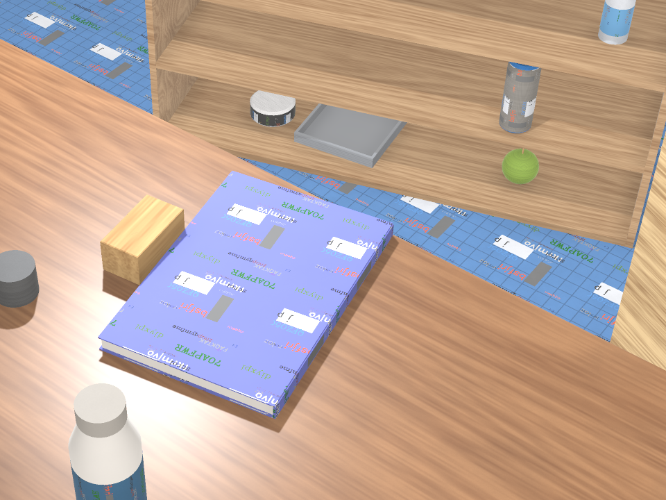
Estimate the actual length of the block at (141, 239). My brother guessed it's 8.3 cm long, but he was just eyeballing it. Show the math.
Depth ≈ 101.6 cm
Edge pixels: (112, 272), (168, 203)
Span in the image = √((168 − 112)² + (272 − 203)²) = 89 px
Focal length ≈ 1330 px
Real span = depth × span in the image / focal length = 101.6 × 89 / 1330 = 6.8 cm
